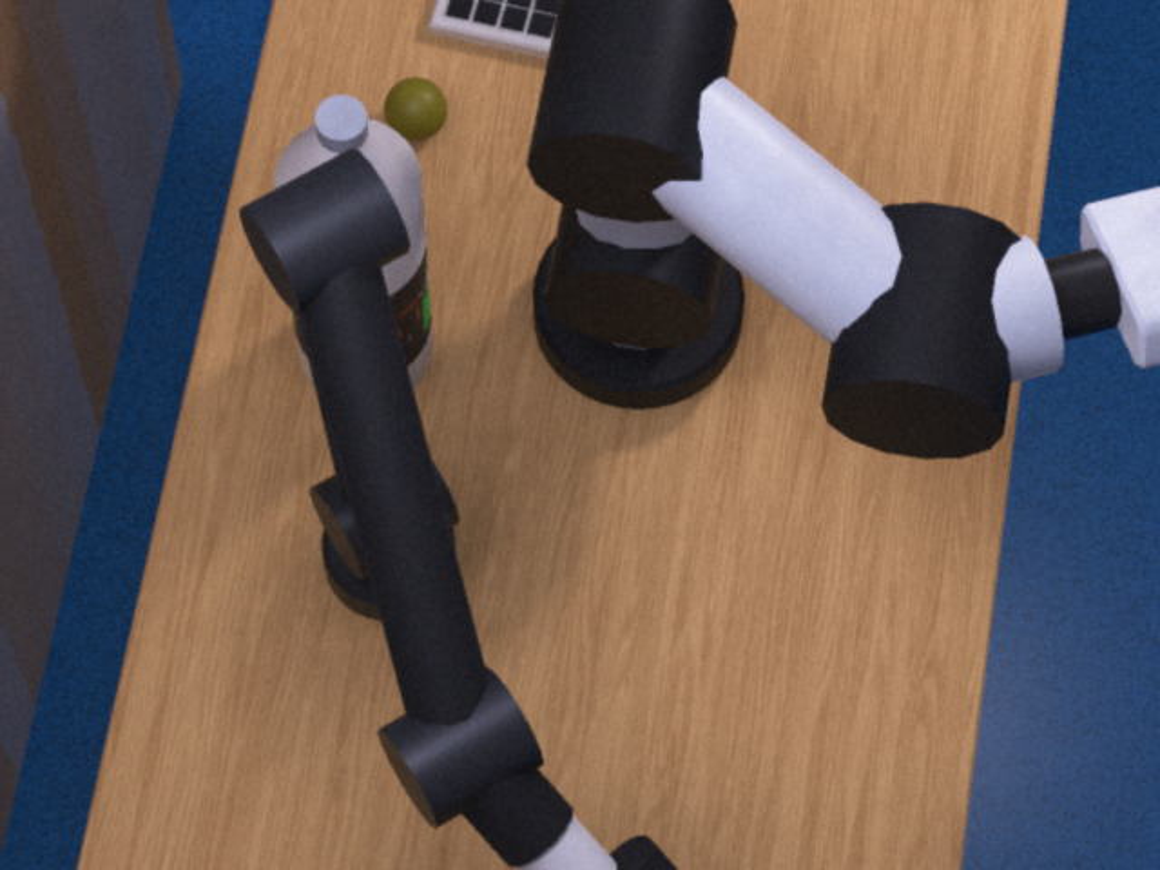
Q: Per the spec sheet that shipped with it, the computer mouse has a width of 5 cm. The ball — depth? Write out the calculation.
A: True size ≈ 4.1 cm
Endpoints: (385, 109), (446, 109)
Size in pixels = 446 − 385 = 61 px
Focal length ≈ 3560 px
Depth = focal length × true size / size in pixels = 3560 × 4.1 / 61 = 239.3 cm
